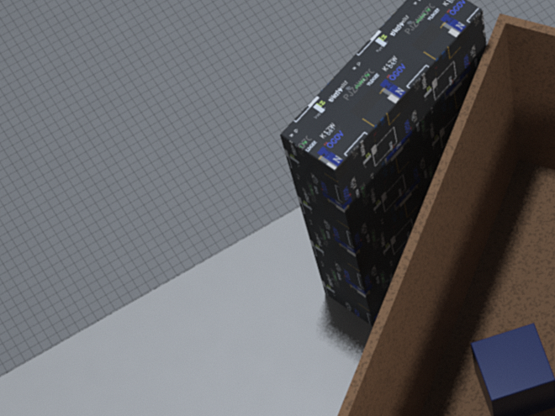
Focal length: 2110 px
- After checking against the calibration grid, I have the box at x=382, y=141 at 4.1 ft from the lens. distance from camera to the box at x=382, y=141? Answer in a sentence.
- The box at x=382, y=141 sits 4.1 ft from the camera.
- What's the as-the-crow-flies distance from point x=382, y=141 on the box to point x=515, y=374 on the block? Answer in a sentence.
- The segment joining point x=382, y=141 on the box and point x=515, y=374 on the block has a length of 0.6 ft.
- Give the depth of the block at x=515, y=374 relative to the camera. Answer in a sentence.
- The distance from the camera to the block at x=515, y=374 is 4.4 ft.
